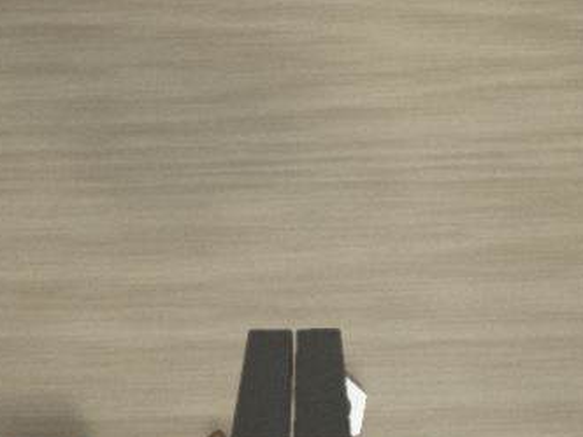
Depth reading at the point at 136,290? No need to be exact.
Approximately 24 cm
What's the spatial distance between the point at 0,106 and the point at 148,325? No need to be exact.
Approximately 11 cm
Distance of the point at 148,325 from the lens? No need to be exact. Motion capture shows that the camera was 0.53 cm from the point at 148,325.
Roughly 24 cm. The 0.53 cm figure must have the wrong number or unit.
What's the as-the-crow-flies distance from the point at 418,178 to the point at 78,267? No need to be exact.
Approximately 15 cm
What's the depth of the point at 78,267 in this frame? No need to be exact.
Approximately 24 cm
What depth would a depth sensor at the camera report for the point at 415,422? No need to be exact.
Approximately 24 cm
